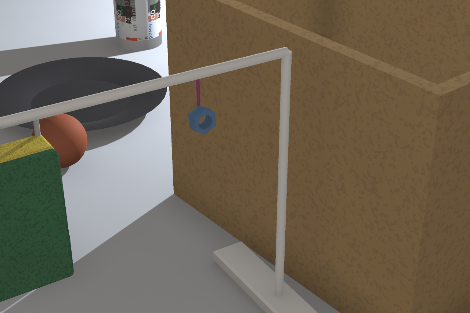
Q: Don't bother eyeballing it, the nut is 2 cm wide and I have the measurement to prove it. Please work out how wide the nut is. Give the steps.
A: True size = 2.0 cm, as given
No estimate is needed, so the answer is 2.0 cm.
